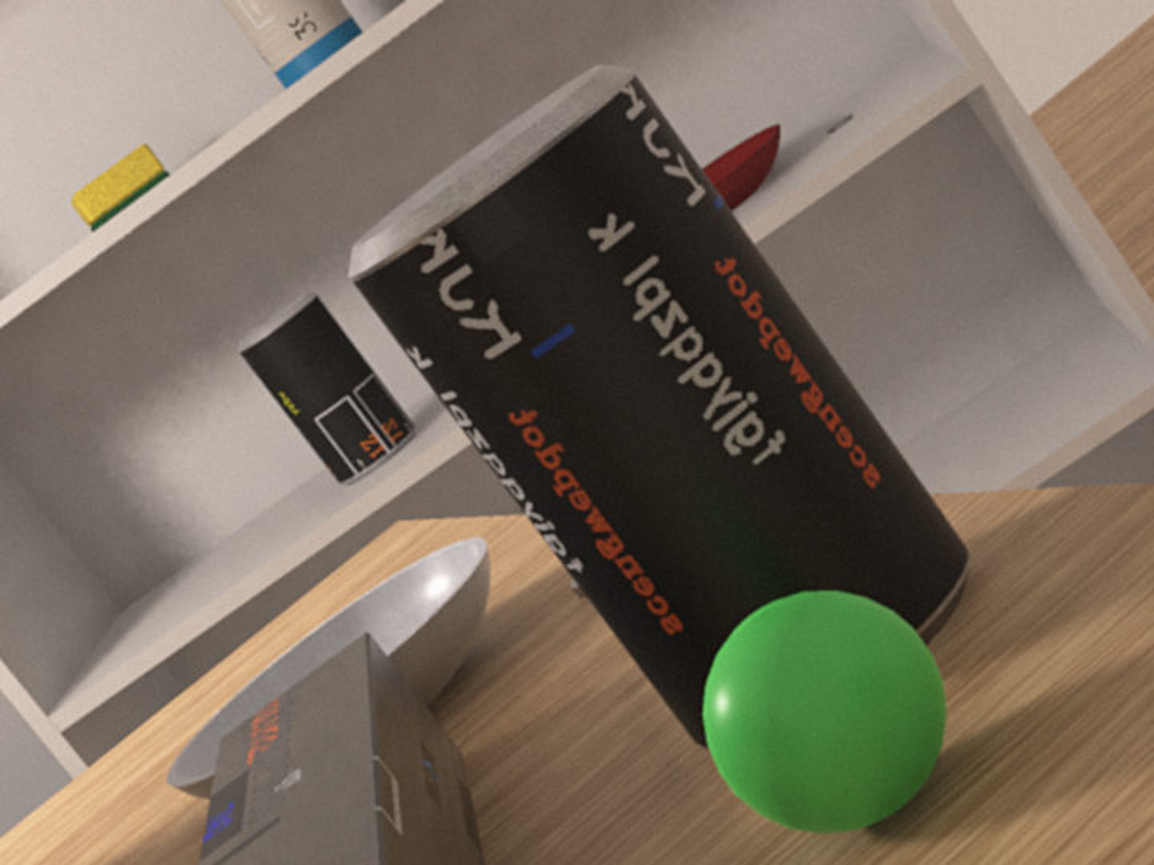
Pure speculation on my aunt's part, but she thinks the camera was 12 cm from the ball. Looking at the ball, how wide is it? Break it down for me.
Depth ~ 41.8 cm
Endpoints: (717, 658), (934, 766)
Apparent span = sqrt((934 - 717)**2 + (766 - 658)**2) = 242 px
Focal length ~ 2600 px
Physical span = depth * apparent span / focal length = 41.8 * 242 / 2600 = 3.9 cm
